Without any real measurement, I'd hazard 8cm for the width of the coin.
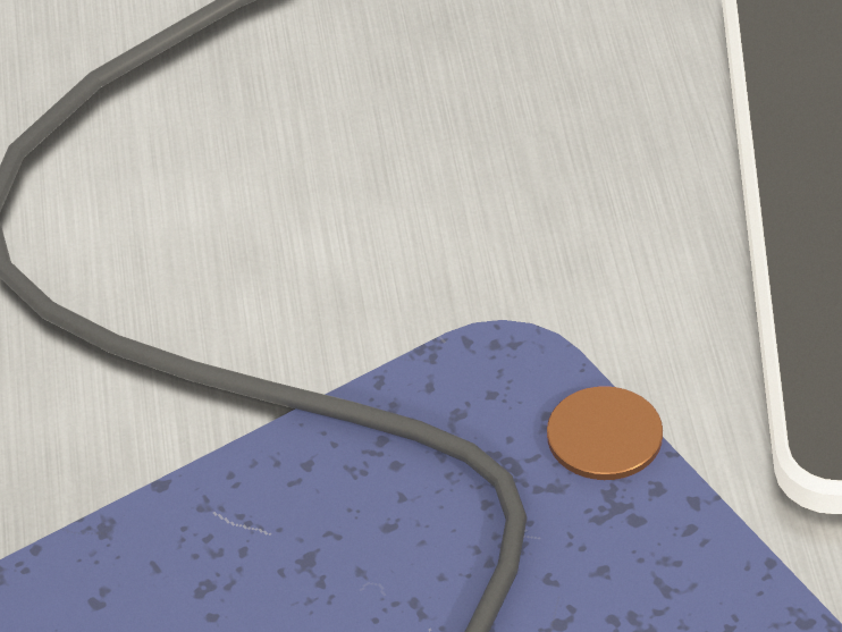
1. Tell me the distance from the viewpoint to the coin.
47cm
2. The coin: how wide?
2cm
